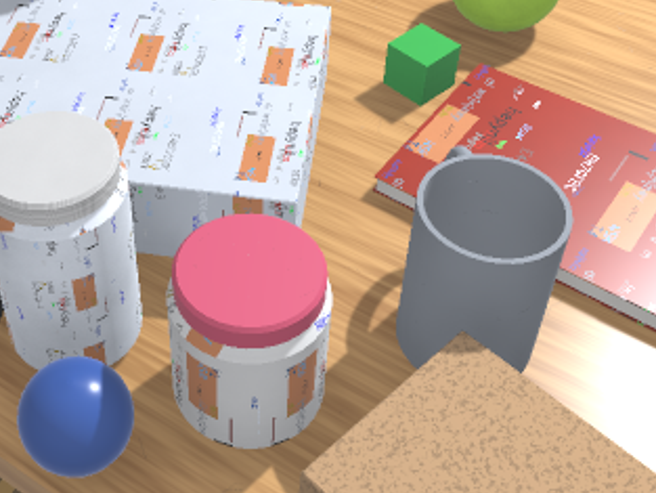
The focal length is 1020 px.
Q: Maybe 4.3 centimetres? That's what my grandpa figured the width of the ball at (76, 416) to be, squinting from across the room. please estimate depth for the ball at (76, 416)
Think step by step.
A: True size ≈ 5.4 cm
Endpoints: (17, 417), (133, 417)
Size in pixels = 133 - 17 = 116 px
Distance from the camera = focal length × true size / size in pixels = 1020 × 5.4 / 116 = 47.5 cm
